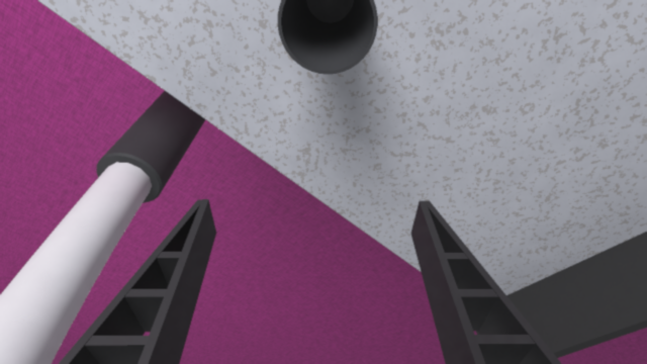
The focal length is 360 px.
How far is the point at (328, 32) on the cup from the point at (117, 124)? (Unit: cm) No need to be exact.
~137 centimetres.

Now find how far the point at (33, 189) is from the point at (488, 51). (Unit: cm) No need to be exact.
~201 centimetres.

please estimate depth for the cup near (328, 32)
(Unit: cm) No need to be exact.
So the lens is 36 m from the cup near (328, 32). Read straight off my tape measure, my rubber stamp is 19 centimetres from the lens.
That 36 m doesn't fit this picture. I'd estimate 36 centimetres.

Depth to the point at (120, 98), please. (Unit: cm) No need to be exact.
~137 centimetres.

